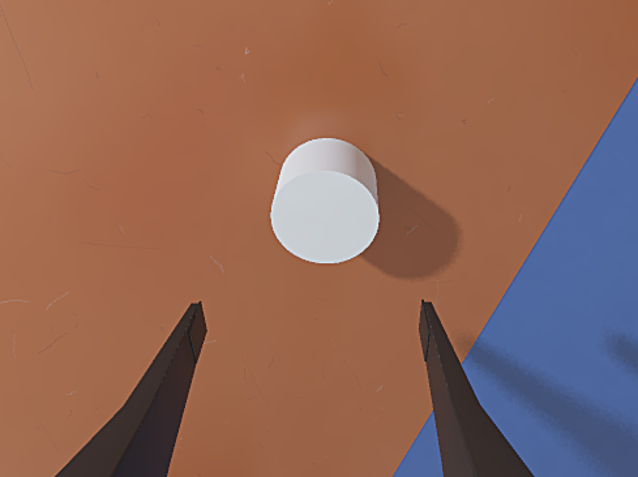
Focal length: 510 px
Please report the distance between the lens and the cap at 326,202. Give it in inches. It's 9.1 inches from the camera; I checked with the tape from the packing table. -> 9.1
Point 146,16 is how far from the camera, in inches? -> 9
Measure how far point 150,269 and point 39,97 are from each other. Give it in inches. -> 4.1
